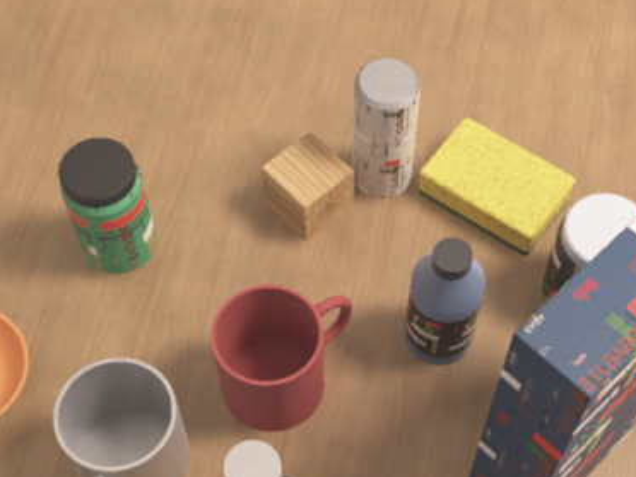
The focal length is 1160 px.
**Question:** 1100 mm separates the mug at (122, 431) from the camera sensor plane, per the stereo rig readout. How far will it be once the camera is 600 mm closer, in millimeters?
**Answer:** 500

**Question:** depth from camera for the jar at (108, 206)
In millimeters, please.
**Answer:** 1088

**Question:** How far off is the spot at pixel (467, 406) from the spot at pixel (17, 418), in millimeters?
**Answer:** 435

